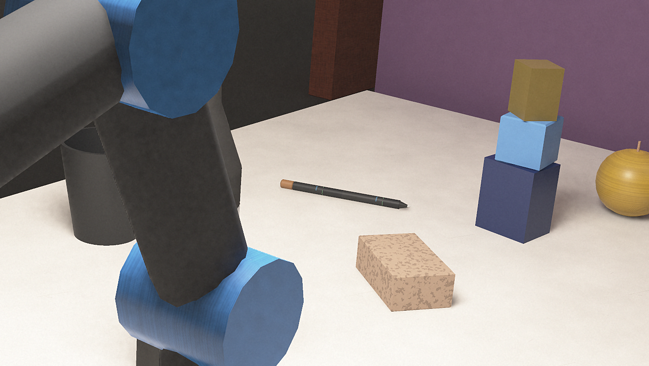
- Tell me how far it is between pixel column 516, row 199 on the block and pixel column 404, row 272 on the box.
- 7.4 in.
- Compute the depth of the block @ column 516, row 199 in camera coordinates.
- 36.3 in.
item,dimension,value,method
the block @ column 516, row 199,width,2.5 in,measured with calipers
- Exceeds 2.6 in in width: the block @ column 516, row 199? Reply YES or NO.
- NO.
